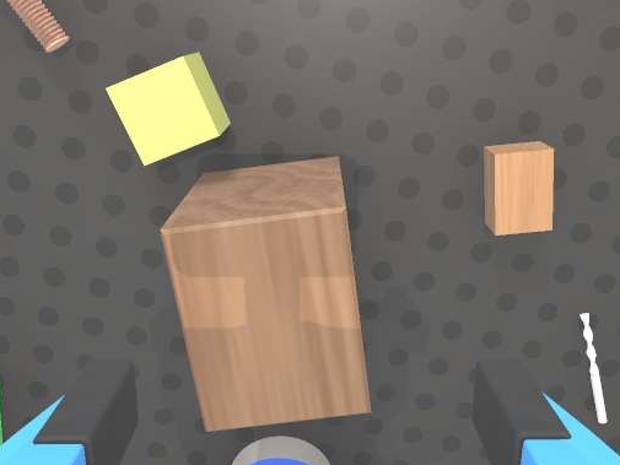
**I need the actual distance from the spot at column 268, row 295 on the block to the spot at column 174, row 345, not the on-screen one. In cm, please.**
10.5 cm

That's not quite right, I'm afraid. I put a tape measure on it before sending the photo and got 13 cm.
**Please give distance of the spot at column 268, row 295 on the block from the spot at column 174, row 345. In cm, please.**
13 cm

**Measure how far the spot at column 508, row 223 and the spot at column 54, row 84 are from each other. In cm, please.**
23 cm

